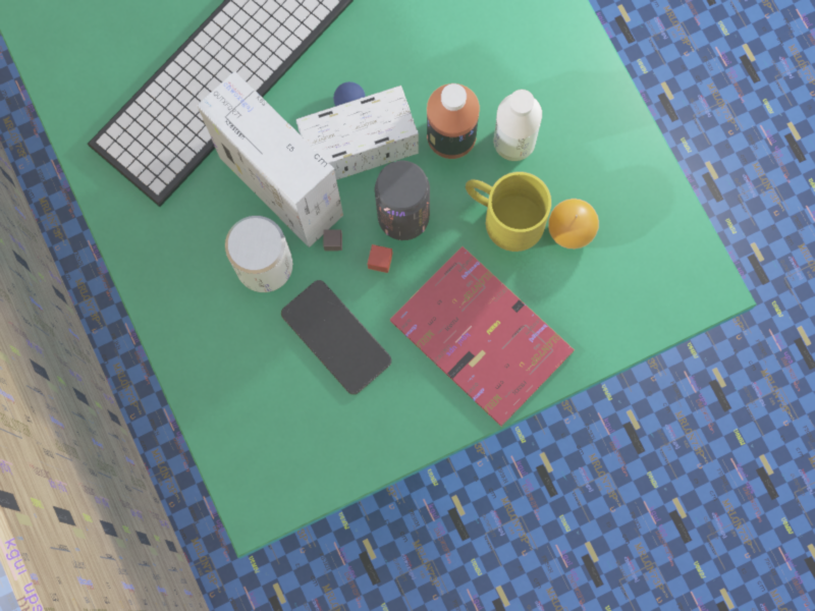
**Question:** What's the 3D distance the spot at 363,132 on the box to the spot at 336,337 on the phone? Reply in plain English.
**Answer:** About 0.9 ft apart.

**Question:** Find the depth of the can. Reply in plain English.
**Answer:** Approximately 5.7 ft.

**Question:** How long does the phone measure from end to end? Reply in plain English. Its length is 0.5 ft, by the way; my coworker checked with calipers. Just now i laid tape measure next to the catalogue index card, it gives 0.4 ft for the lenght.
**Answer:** The answer is 0.5 ft.

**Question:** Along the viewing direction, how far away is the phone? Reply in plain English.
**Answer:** The camera is 6.1 ft from the phone.

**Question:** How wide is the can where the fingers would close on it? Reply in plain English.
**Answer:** 0.2 ft wide.

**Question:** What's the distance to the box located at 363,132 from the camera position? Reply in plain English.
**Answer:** 6.1 ft from the camera.

